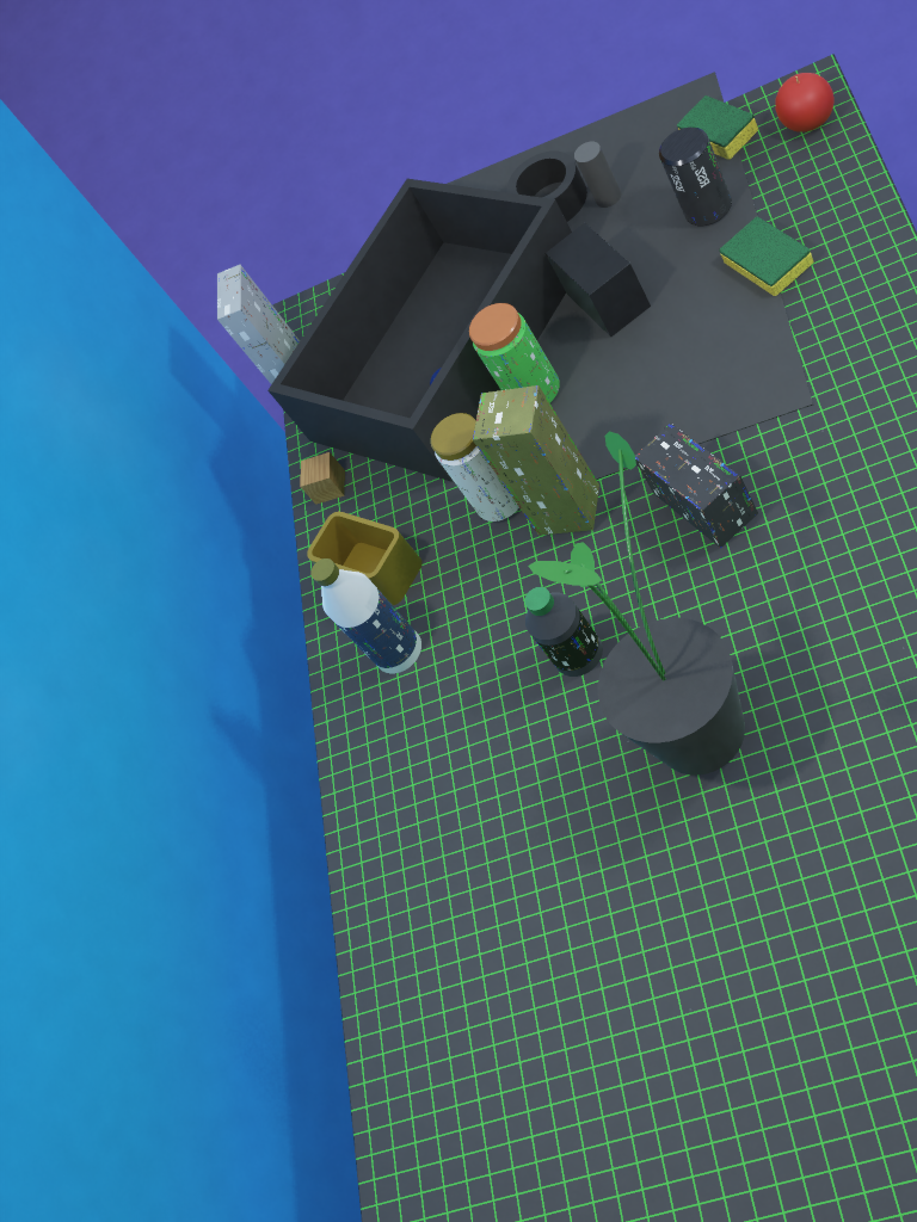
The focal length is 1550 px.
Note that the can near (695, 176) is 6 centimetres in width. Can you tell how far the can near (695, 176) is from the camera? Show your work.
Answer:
Real size = 6.0 cm (your figure)
Endpoints: (672, 185), (718, 167)
Apparent size = √((718 − 672)² + (185 − 167)²) = 49 px
Depth = focal length × real size ÷ apparent size = 1550 × 6.0 ÷ 49 = 189.8 cm
